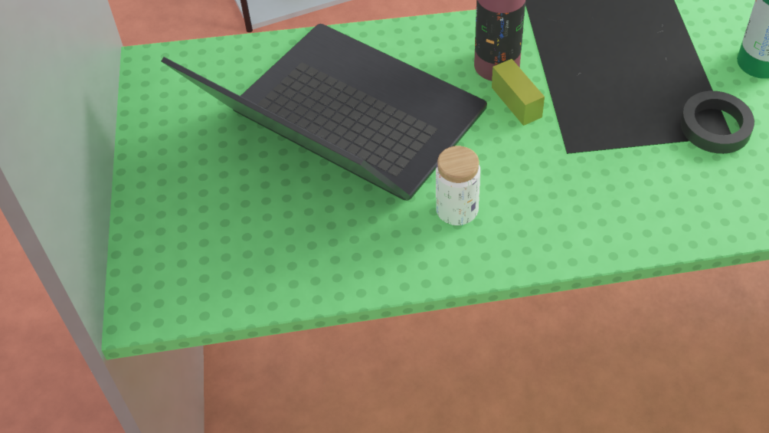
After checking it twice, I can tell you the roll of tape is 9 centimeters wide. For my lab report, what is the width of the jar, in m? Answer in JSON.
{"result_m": 0.05}
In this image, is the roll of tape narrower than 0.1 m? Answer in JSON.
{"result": true}
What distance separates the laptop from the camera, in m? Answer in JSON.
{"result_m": 1.29}
